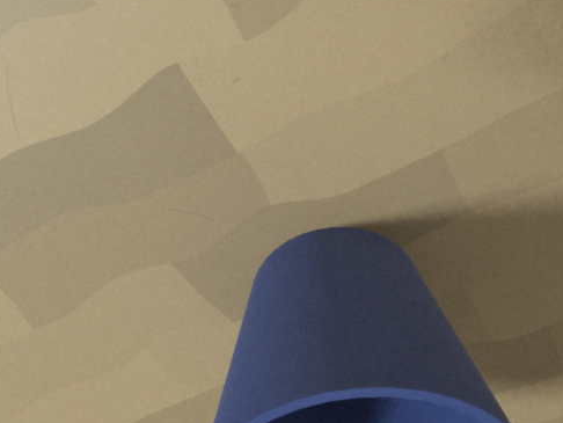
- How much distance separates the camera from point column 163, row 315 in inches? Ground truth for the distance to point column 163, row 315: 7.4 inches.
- 7.4 inches.
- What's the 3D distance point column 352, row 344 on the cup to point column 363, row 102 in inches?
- ~2.3 inches.
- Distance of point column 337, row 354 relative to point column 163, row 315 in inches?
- ~3.1 inches.
